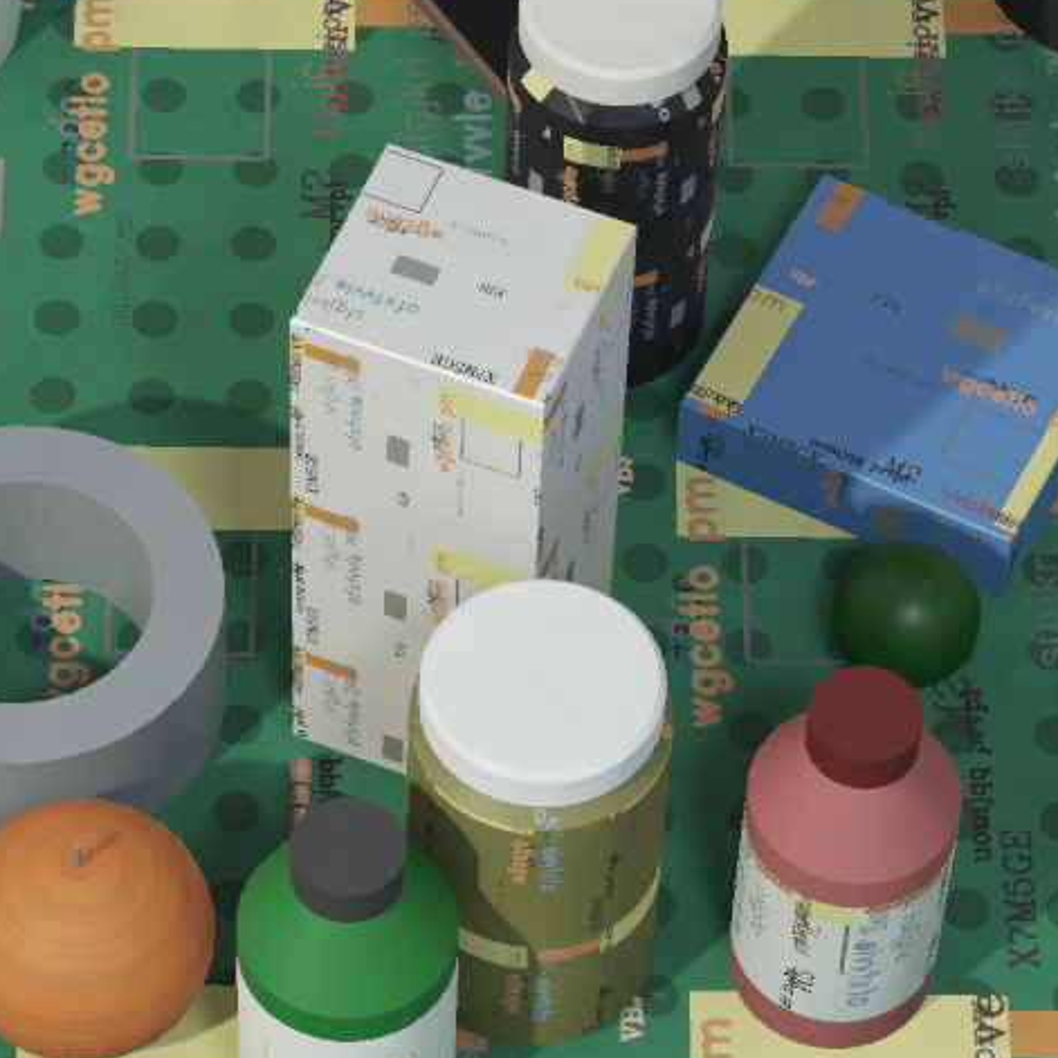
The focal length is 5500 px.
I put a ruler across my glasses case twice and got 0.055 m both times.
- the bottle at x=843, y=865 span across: 0.06 m
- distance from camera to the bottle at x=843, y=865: 1.44 m
